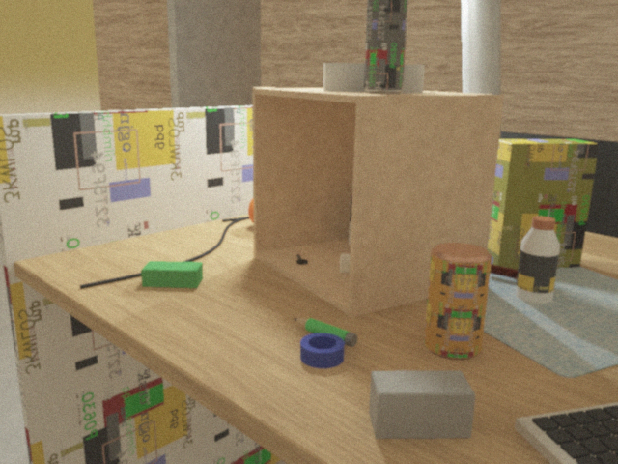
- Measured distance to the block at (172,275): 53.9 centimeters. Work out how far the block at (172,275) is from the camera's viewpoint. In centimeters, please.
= 53.9
